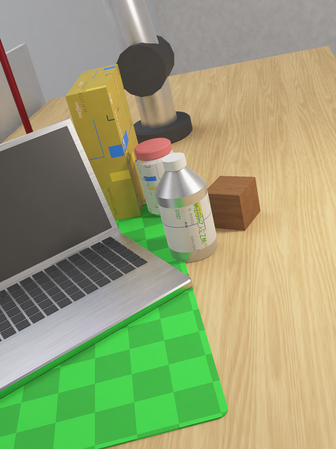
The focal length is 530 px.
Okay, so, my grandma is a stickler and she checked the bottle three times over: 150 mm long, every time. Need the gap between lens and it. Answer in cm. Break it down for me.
Real size = 15.0 cm (your figure)
Edge pixels: (172, 153), (196, 260)
Size in the image = √((196 − 172)² + (260 − 153)²) = 110 px
Depth = focal length × real size ÷ size in the image = 530 × 15.0 ÷ 110 = 72.3 cm
